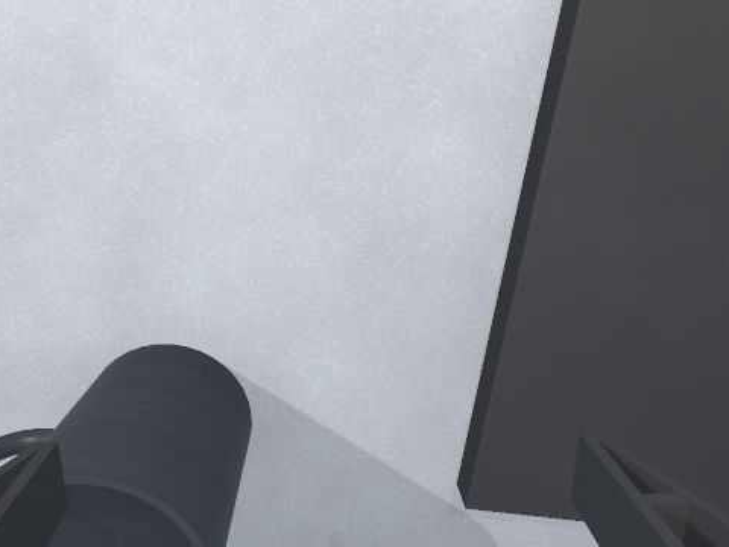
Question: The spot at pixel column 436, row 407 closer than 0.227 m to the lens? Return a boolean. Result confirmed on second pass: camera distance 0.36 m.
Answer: false

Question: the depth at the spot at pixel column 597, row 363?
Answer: about 0.33 m

